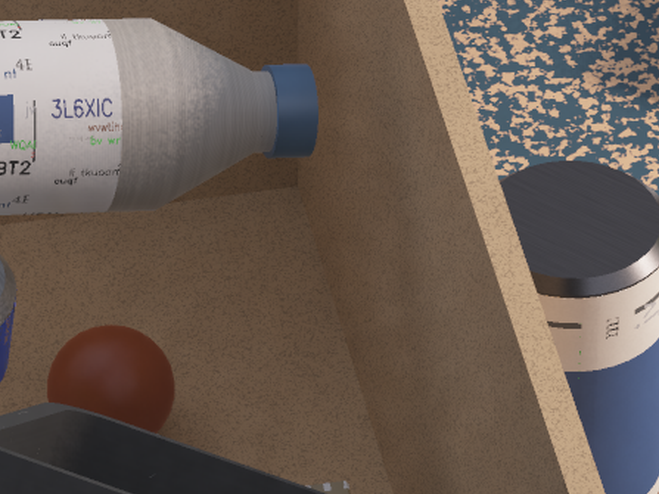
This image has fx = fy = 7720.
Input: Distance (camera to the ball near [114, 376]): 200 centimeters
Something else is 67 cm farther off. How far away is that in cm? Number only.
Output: 267
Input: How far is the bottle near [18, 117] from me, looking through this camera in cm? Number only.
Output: 189
